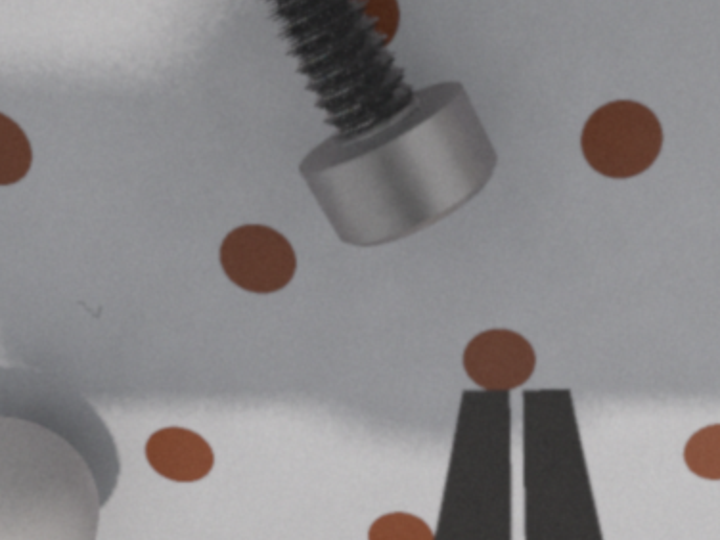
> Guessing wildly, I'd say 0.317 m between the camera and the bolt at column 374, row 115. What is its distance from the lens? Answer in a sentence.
The distance from the camera to the bolt at column 374, row 115 is 0.108 m.
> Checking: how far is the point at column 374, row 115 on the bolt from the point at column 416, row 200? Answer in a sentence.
From the point at column 374, row 115 on the bolt to the point at column 416, row 200 it is 0.012 m.
